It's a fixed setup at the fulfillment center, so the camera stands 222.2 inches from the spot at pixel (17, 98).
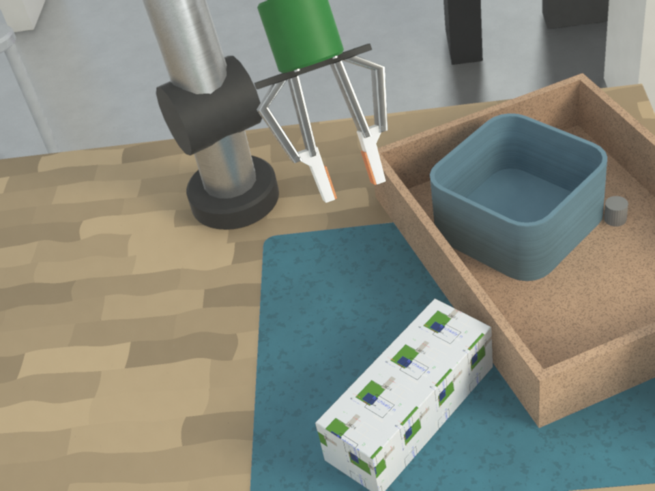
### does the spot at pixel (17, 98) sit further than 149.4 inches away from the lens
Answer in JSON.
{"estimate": true}

